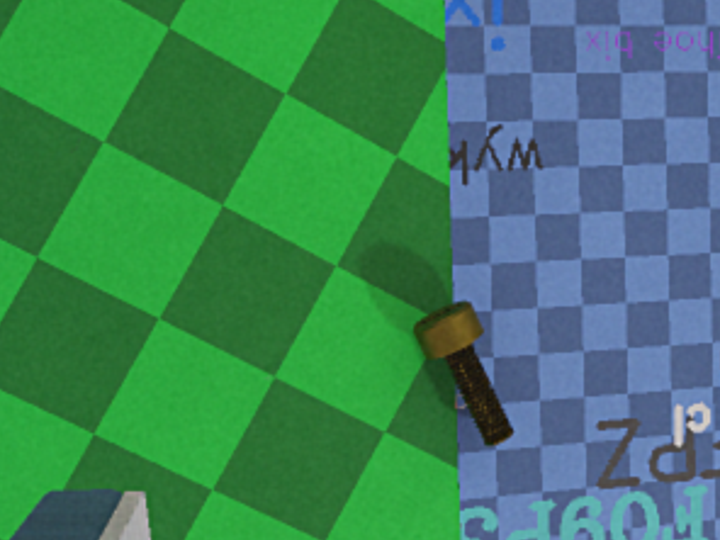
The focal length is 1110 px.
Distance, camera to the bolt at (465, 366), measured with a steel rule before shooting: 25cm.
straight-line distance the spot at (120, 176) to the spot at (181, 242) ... 2cm
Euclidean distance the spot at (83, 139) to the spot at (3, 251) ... 3cm
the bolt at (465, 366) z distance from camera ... 25cm
